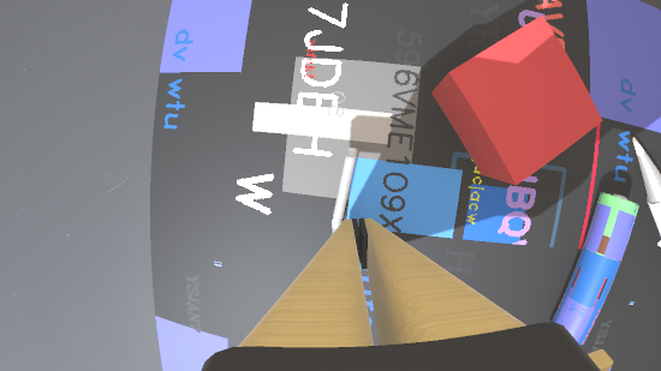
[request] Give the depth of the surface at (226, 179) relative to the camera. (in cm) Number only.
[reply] 15.5
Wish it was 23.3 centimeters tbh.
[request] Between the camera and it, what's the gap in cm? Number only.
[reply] 15.5
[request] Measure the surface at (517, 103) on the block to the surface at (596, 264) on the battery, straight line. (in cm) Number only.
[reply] 8.6
